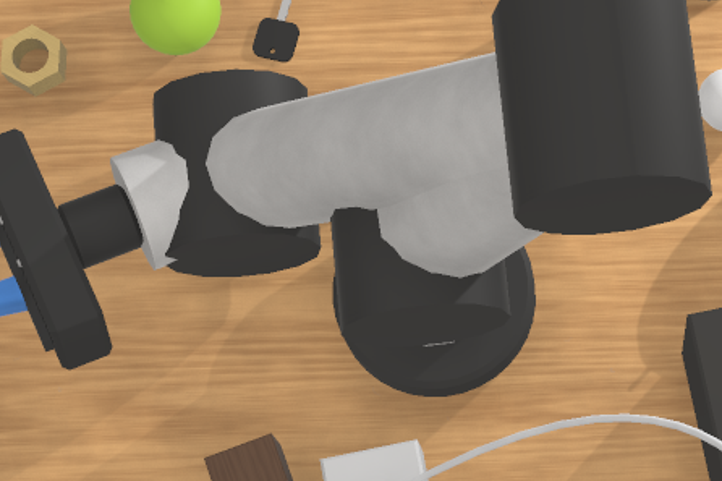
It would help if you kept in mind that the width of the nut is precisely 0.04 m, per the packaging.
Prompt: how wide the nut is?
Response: 0.04 m

